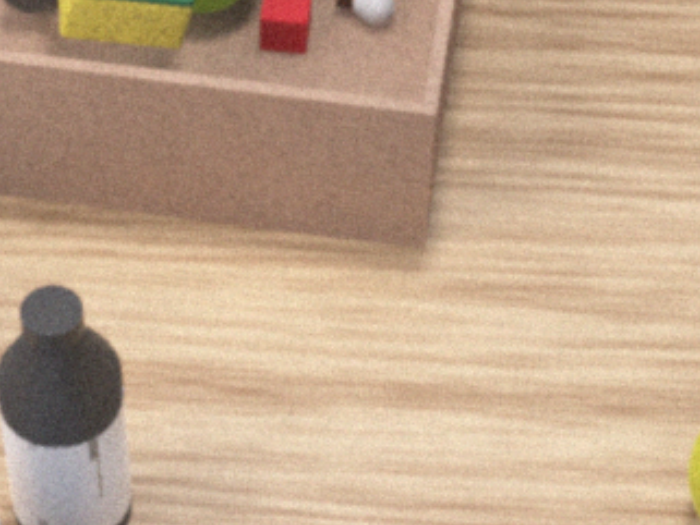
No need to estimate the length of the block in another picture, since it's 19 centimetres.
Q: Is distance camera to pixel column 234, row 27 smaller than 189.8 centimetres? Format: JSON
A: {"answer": true}
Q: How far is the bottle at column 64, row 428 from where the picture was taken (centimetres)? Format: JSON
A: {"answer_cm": 117.2}
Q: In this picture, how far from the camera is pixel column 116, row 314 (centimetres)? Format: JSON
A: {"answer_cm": 136.5}
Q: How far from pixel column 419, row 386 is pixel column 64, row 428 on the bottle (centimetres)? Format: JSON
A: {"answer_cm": 24.4}
